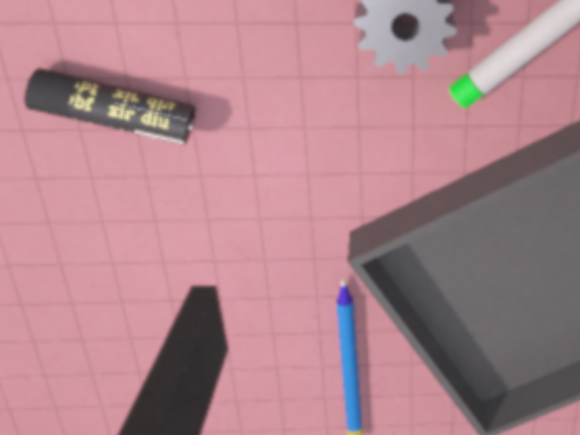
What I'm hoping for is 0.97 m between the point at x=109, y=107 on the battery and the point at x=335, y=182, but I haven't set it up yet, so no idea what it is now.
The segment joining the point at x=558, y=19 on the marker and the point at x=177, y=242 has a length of 0.214 m.
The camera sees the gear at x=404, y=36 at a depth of 0.272 m.
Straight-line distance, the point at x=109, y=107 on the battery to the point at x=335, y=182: 0.105 m.
